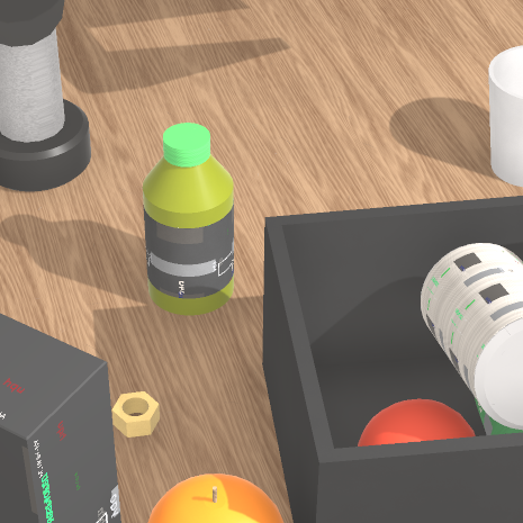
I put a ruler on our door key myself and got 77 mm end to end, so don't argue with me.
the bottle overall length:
131 mm.
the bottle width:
58 mm.
